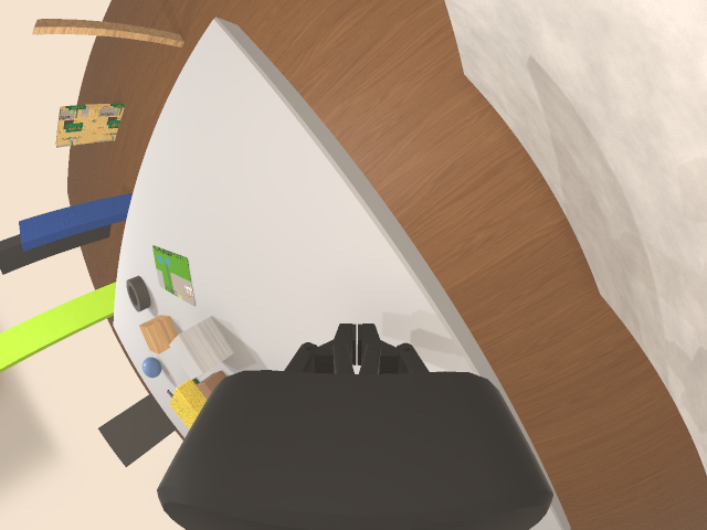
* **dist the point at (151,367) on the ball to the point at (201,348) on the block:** 26.7 centimetres.
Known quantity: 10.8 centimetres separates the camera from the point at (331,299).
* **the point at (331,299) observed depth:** 10.8 centimetres.
